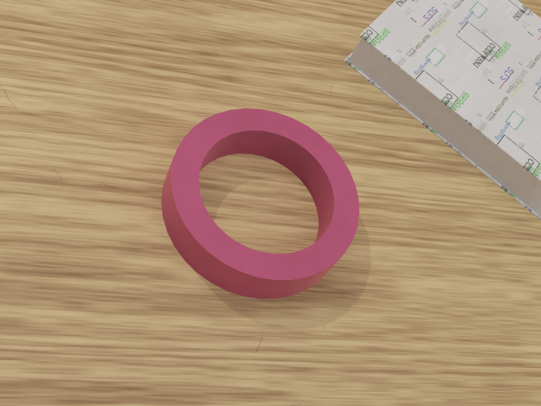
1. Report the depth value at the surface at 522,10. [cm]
60 centimeters
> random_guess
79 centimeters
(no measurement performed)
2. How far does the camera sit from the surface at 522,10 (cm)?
60 centimeters
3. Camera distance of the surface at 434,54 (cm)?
54.9 centimeters
